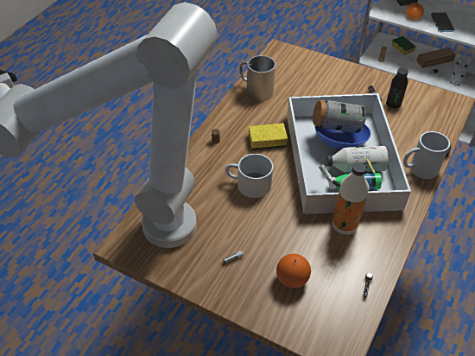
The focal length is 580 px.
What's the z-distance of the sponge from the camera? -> 165 cm.
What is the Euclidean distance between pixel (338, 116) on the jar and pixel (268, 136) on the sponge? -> 20 cm.
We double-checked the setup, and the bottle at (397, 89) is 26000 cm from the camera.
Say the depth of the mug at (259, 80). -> 174 cm.
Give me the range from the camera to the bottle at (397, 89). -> It looks closer to 171 cm, so I'd double-check that 26000 cm.
